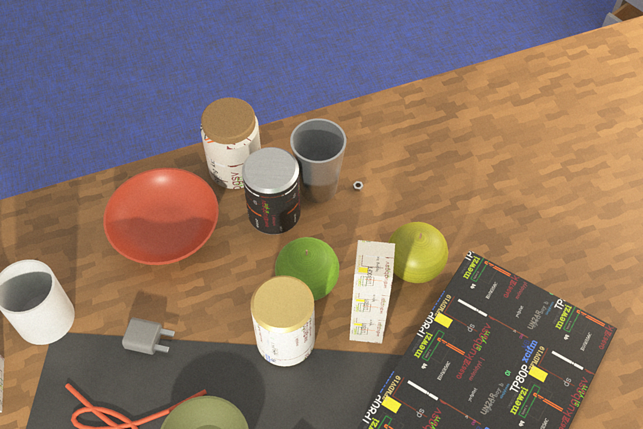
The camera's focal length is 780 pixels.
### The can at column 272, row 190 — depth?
roughly 99.2 centimetres

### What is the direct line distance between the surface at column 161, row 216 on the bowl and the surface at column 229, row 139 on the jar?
roughly 16 centimetres

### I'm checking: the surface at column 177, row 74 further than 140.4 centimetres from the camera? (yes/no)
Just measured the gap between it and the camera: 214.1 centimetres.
yes

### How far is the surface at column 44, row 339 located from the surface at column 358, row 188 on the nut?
roughly 46.6 centimetres

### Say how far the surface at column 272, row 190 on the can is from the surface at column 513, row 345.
roughly 35.3 centimetres

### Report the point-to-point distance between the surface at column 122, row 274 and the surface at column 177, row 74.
roughly 119.2 centimetres

